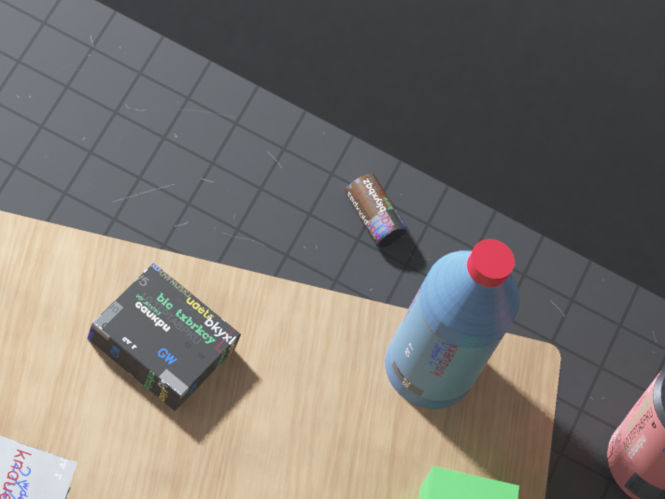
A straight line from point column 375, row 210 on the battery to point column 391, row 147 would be 0.5 m long.
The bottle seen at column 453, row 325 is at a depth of 1.8 m.
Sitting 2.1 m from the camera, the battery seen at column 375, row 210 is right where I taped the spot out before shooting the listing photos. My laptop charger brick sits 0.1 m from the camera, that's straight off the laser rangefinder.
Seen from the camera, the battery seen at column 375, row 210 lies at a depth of 2.1 m.
